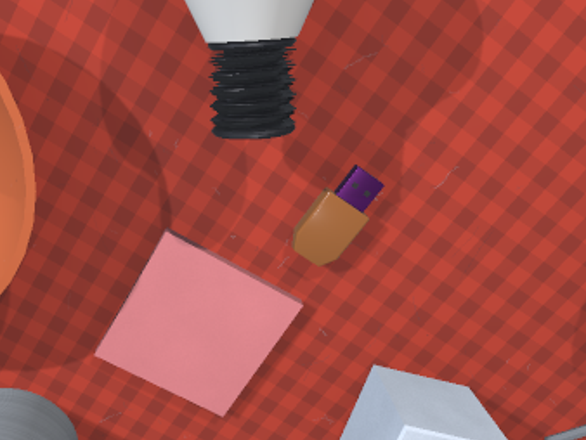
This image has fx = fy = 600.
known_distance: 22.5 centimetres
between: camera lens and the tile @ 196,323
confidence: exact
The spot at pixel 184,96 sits 20.5 centimetres from the camera.
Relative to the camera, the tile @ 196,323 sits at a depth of 22.5 centimetres.
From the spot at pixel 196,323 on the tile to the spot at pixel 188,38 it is 10.1 centimetres.
